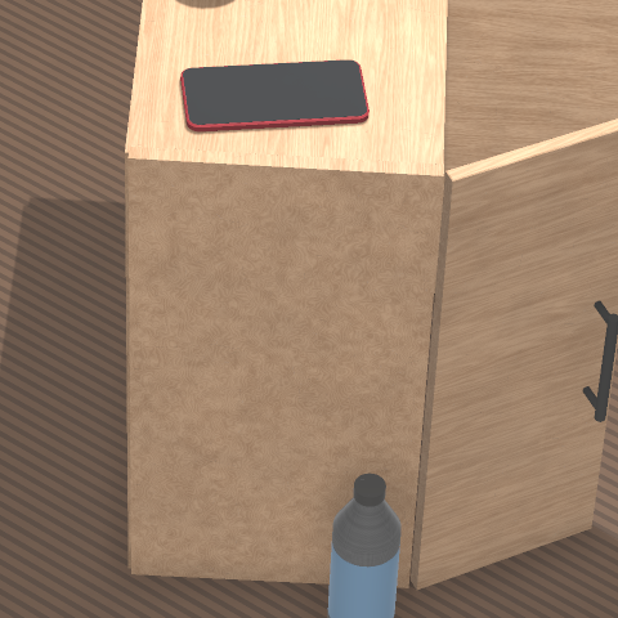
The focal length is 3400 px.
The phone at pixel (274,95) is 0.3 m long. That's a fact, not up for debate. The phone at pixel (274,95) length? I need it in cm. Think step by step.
True span = 30.0 cm (as stated)
So the length is 30.0 cm.
